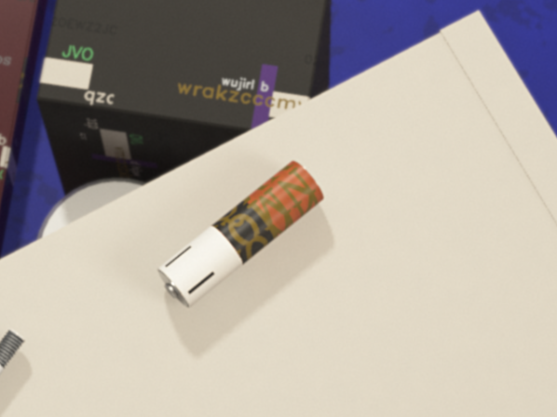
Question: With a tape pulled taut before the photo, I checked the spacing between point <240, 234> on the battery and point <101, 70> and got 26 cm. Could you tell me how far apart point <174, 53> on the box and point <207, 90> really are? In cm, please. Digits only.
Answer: 2.4

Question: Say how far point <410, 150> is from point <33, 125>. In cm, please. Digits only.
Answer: 49.8

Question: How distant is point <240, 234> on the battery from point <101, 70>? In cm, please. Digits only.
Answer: 26

